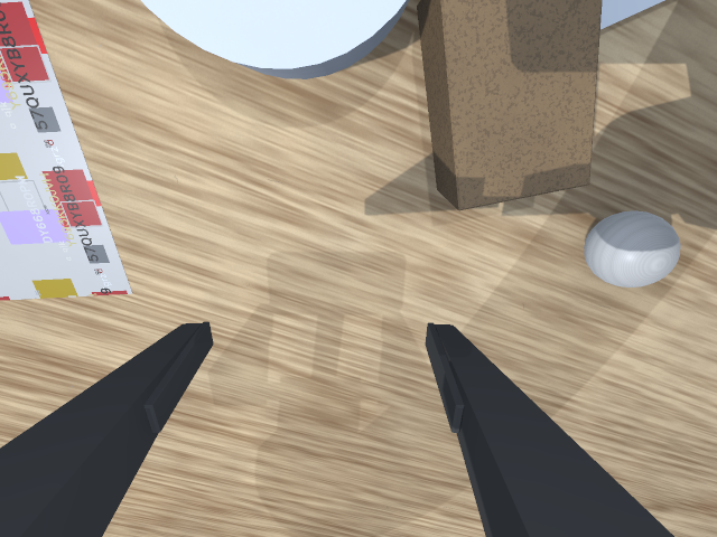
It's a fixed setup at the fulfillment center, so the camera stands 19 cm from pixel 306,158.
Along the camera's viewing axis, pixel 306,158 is 19 cm out.
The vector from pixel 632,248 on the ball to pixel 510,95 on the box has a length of 10 cm.
